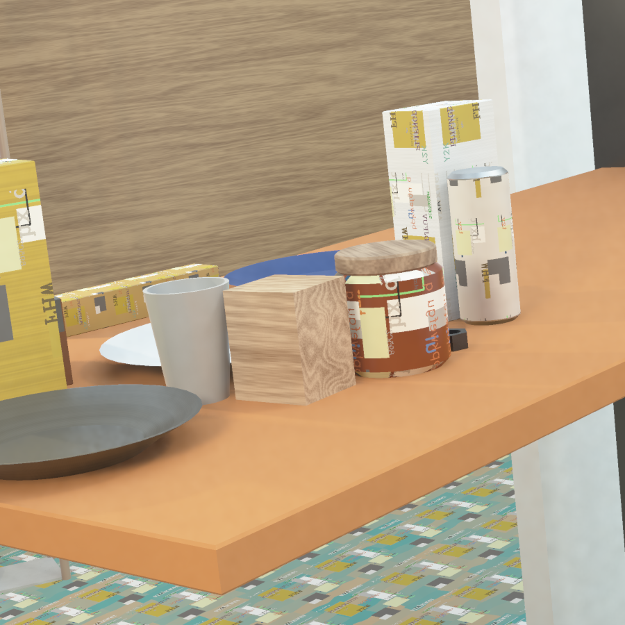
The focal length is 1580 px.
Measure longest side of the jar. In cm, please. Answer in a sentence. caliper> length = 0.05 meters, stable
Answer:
That's given as 5 cm.
